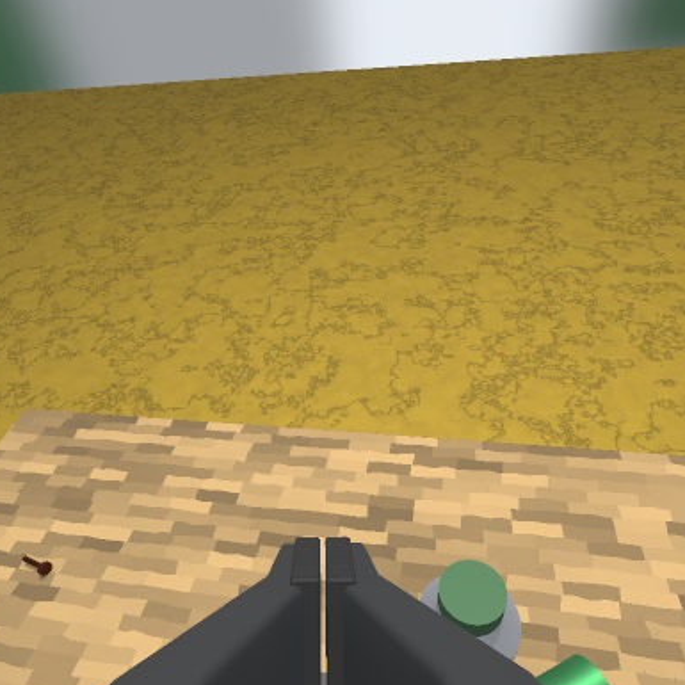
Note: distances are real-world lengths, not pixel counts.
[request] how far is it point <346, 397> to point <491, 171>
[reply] Just about 63.5 inches.
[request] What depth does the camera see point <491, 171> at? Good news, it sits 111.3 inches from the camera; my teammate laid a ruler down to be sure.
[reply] 111.3 inches from the camera.
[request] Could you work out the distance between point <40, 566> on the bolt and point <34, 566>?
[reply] Straight line: 0.4 inches.
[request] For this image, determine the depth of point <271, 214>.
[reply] The depth is 106.6 inches.
